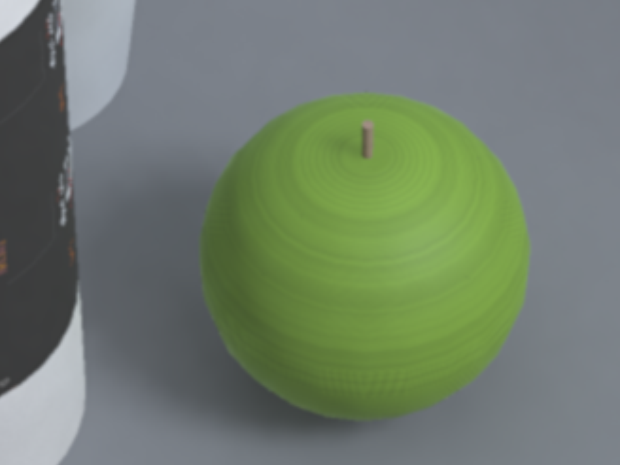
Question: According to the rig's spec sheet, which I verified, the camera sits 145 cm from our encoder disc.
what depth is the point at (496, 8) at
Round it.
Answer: 96 cm

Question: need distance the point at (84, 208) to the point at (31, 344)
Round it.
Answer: 10 cm

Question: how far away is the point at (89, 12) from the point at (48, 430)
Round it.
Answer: 11 cm

